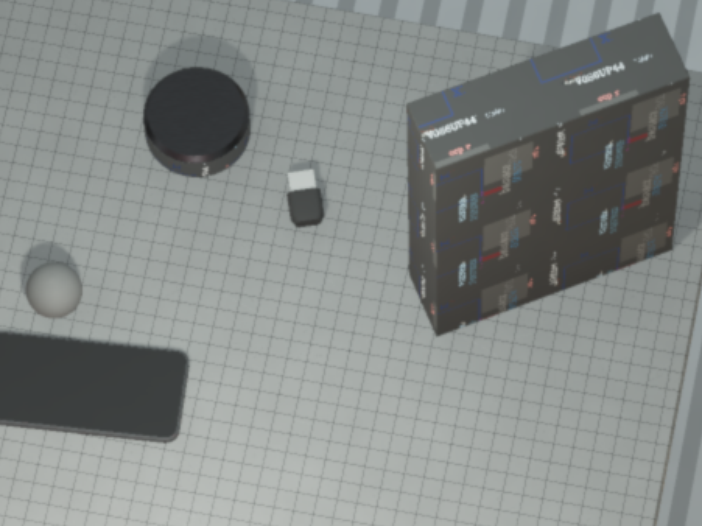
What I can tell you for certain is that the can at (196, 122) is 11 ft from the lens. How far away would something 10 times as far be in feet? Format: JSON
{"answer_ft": 110}
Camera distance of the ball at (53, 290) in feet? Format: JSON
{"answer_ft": 10.8}
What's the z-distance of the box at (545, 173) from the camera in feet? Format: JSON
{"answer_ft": 10.3}
